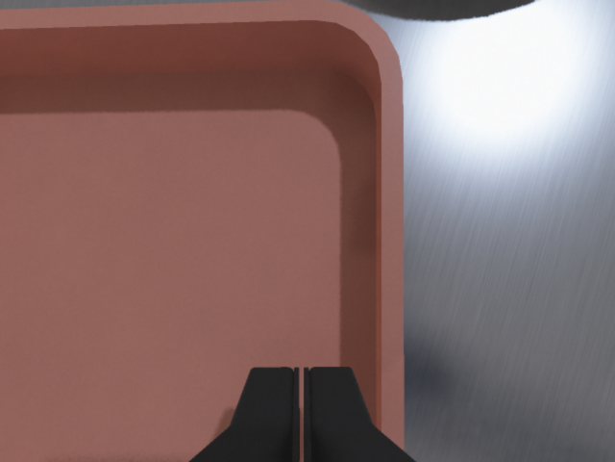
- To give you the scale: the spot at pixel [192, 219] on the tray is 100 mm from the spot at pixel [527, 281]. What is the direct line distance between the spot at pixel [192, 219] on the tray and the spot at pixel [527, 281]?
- 100 mm
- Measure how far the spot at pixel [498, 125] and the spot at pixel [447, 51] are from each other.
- 27 mm
